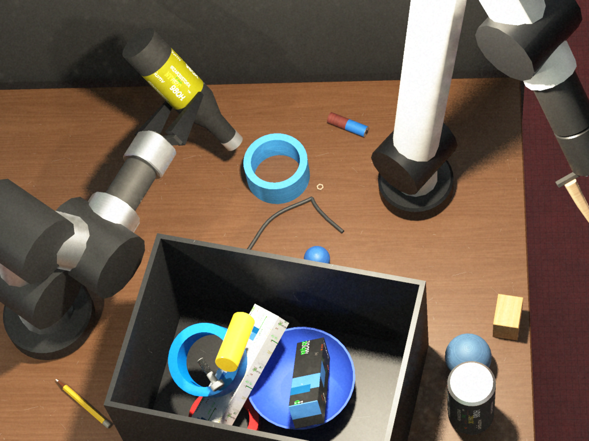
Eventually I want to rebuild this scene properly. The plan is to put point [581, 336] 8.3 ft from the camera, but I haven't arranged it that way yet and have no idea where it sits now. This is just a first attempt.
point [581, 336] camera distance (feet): 10.1
